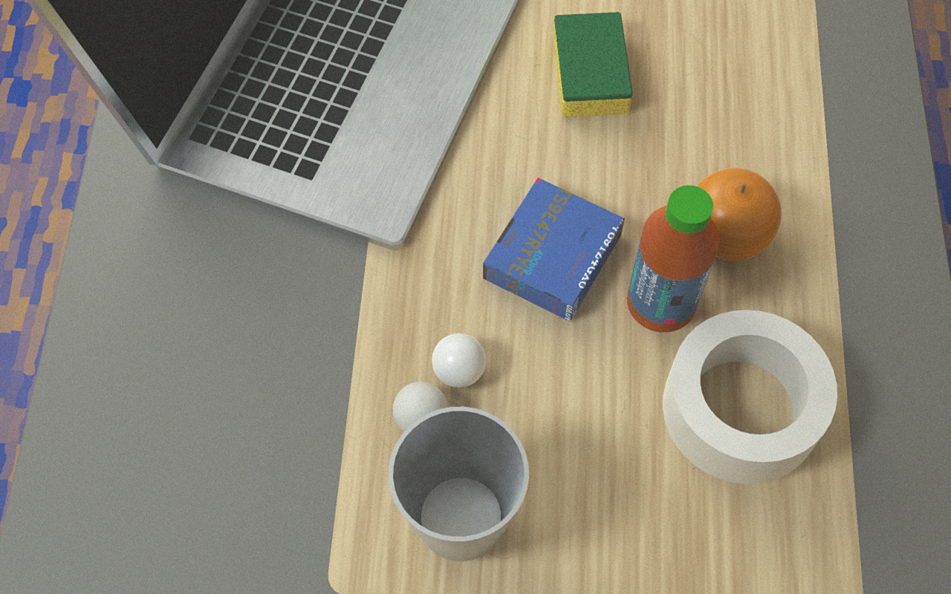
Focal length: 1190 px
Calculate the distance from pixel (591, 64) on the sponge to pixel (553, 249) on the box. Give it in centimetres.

~17.8 cm

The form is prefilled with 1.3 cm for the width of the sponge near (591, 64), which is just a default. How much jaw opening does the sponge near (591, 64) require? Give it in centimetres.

~6 cm

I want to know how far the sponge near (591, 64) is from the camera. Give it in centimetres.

~99 cm

